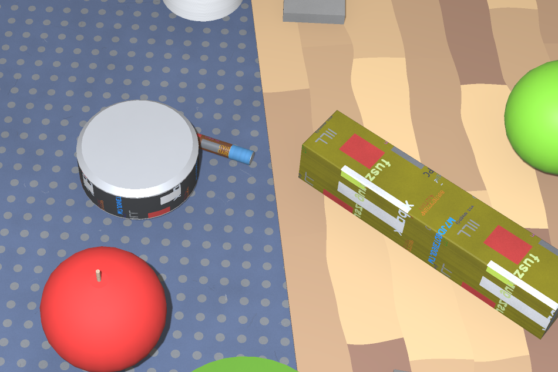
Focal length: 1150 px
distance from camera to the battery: 82 centimeters
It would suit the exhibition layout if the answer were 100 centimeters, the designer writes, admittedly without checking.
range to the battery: 82 centimeters
